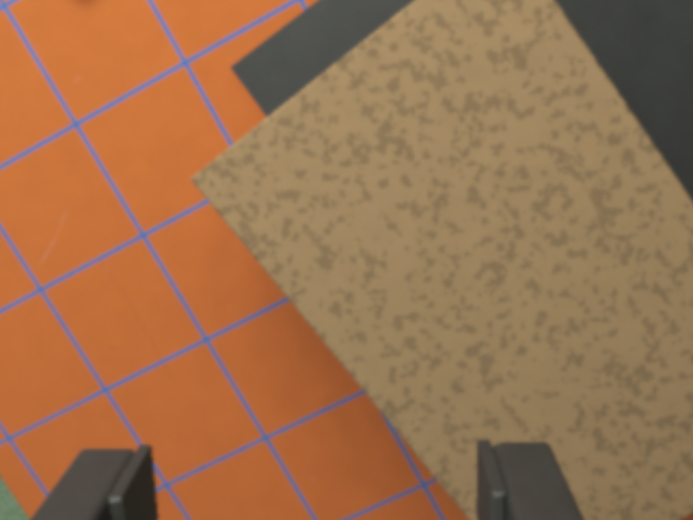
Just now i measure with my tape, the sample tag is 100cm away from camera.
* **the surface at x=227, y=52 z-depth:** 30.7cm.
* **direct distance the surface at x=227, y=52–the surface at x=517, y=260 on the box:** 14.9cm.
